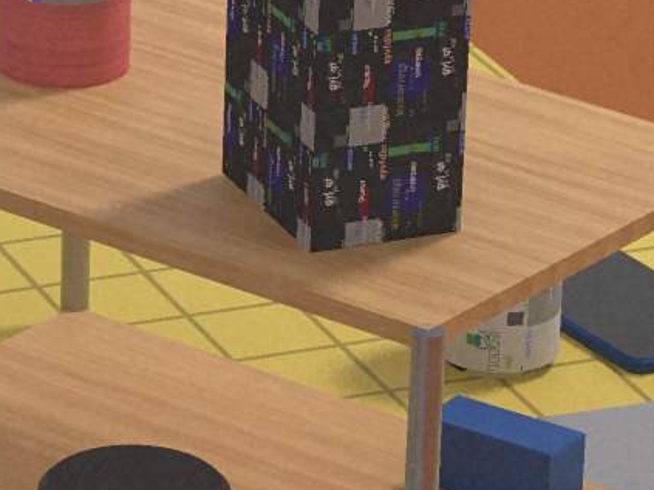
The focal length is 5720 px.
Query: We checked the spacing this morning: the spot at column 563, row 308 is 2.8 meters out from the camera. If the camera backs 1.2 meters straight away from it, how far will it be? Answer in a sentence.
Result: It works out to 4 meters.
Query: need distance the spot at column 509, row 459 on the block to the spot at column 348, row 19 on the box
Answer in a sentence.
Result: It comes to 0.3 meters.
